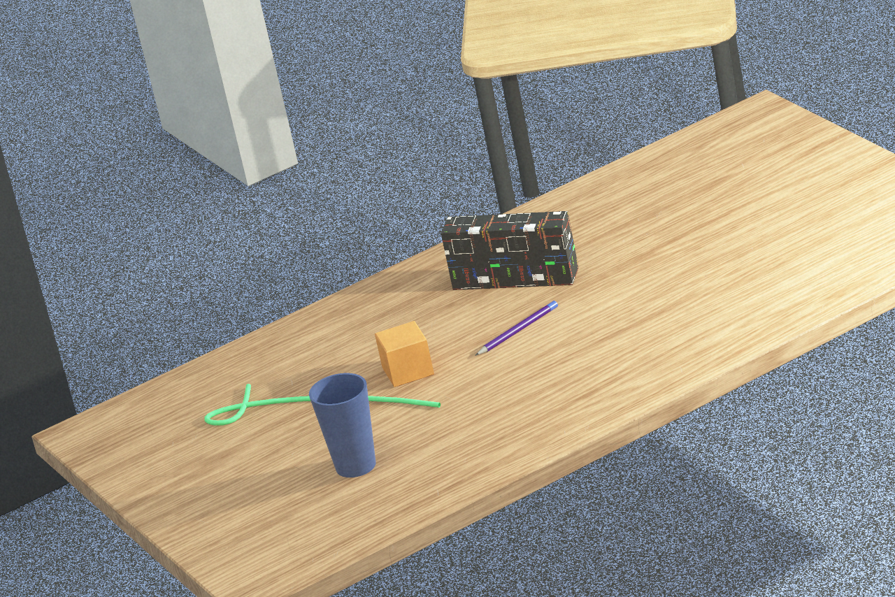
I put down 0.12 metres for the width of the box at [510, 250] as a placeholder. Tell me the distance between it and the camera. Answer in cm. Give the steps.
Real size ≈ 9.5 cm
Endpoints: (508, 214), (511, 287)
Size in pixels = √((511 - 508)² + (287 - 214)²) = 73 px
Focal length ≈ 3390 px
Distance from the camera = focal length × real size / size in pixels = 3390 × 9.5 / 73 = 441.2 cm
